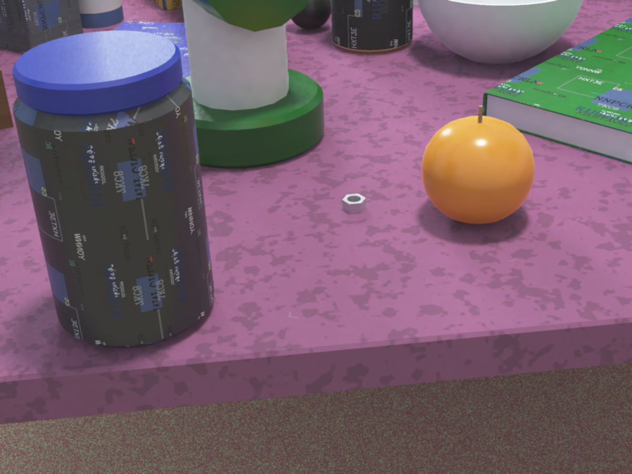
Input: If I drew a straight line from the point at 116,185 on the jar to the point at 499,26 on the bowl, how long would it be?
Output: 0.431 meters
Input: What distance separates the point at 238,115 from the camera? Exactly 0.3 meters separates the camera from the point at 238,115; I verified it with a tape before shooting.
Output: 0.3 meters
